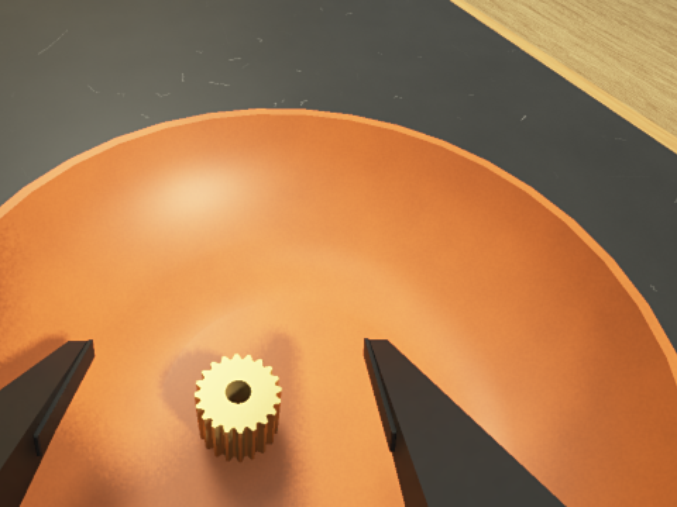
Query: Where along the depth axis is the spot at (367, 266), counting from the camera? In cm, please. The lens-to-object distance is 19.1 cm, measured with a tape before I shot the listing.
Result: 19.1 cm
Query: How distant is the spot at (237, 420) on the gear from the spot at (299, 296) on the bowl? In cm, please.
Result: approximately 5.6 cm
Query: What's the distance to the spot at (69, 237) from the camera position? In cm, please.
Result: approximately 16.1 cm
